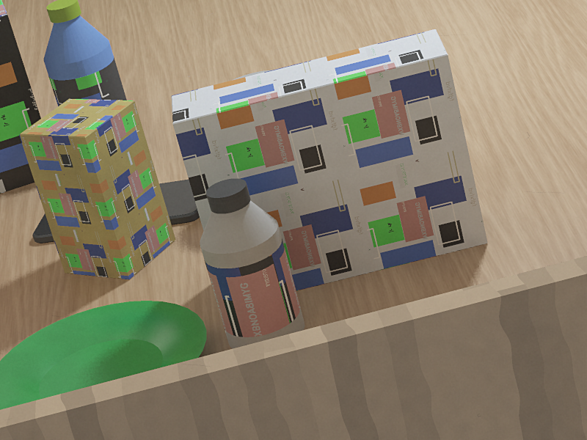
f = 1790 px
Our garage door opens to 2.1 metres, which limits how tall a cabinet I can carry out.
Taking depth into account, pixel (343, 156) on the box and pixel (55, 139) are 0.25 metres apart.
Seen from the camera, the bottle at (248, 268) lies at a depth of 1.29 metres.
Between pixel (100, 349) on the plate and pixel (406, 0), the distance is 0.7 metres.
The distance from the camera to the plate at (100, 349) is 1.37 metres.
